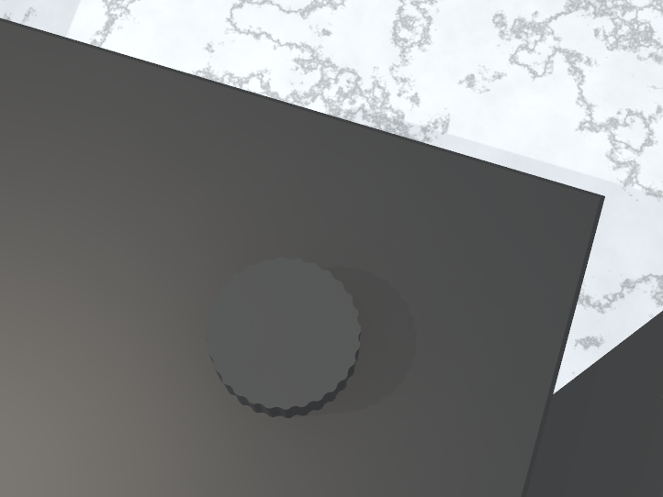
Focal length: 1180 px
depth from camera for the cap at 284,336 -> 41.6cm.
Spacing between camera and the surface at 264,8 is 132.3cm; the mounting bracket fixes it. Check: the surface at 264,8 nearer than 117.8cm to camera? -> No.
